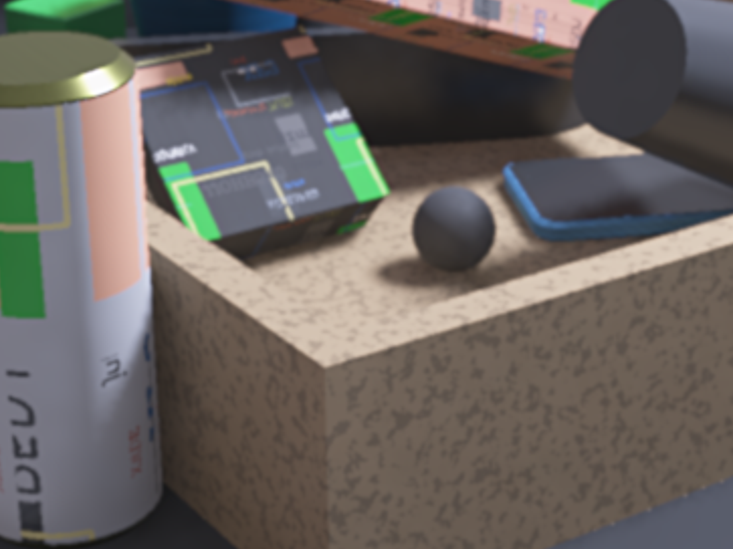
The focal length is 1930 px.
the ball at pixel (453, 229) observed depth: 67.3 centimetres
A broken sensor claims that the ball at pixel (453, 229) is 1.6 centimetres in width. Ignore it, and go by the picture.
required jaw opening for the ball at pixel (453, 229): 2.9 centimetres
